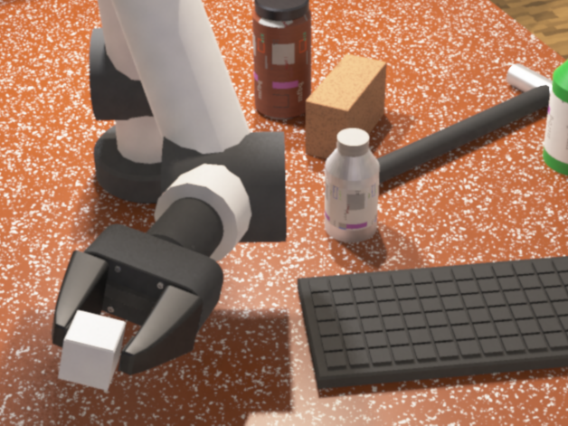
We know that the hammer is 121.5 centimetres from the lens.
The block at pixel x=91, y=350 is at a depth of 72.9 centimetres.
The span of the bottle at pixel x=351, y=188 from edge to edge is 4.9 centimetres.
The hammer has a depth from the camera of 121.5 centimetres.
